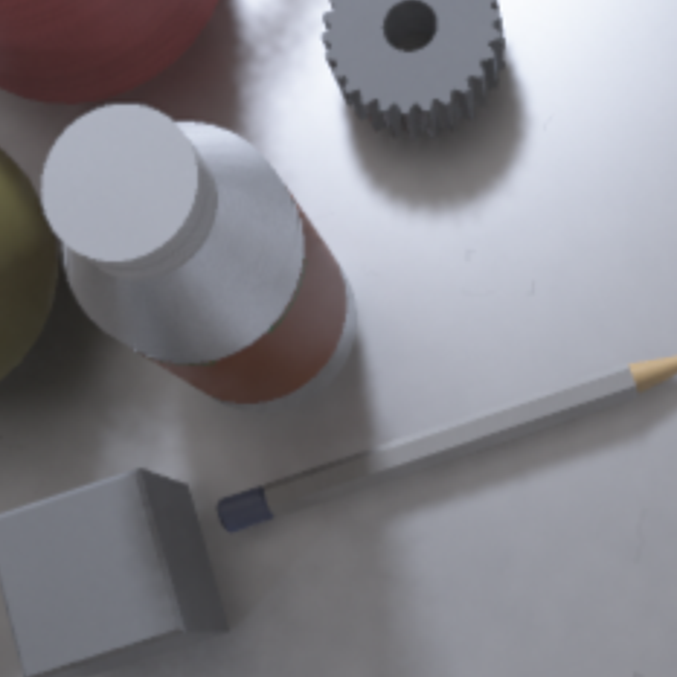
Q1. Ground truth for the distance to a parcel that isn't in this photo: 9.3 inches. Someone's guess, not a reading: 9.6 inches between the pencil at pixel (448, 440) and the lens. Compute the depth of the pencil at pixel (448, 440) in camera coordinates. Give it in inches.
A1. 12.8 inches.

